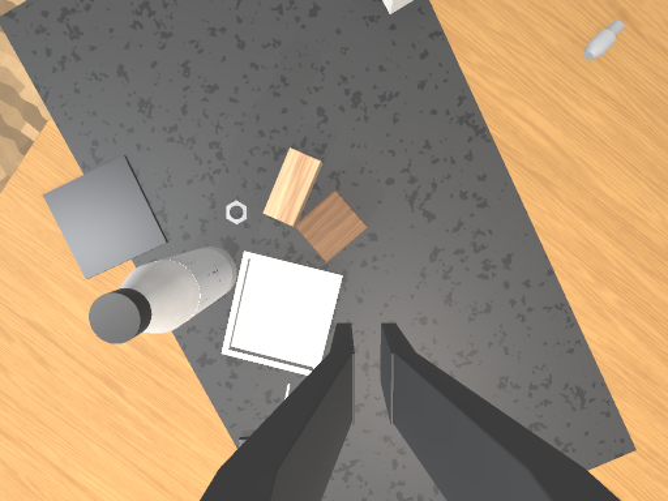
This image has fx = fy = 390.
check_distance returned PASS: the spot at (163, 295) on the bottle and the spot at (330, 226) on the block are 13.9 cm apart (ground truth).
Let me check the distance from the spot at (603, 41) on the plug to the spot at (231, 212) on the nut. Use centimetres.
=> 33
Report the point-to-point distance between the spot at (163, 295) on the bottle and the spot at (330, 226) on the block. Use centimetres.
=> 13.9
